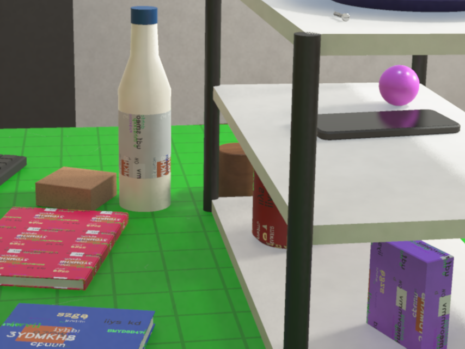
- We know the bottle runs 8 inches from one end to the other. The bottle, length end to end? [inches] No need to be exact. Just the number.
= 8
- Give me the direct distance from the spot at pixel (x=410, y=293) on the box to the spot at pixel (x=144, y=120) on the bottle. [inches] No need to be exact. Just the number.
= 15
